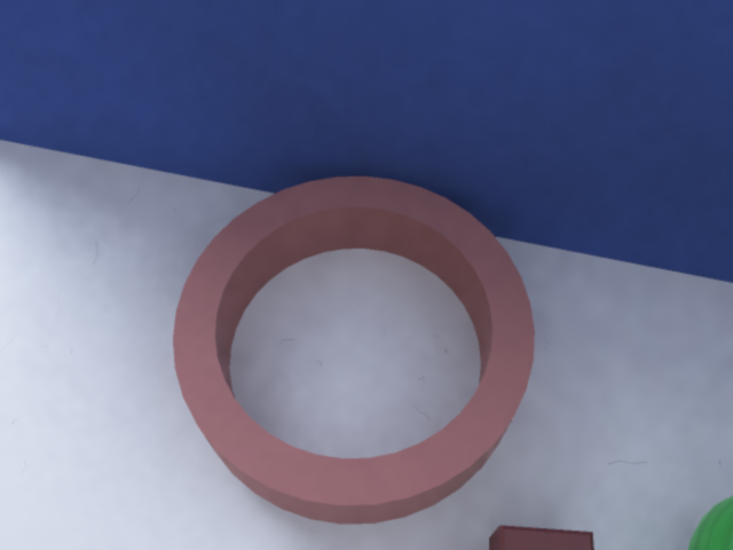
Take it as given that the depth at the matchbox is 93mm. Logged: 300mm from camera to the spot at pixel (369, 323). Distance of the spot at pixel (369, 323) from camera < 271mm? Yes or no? No.
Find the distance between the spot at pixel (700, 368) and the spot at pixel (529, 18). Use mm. Straight line: 159mm.
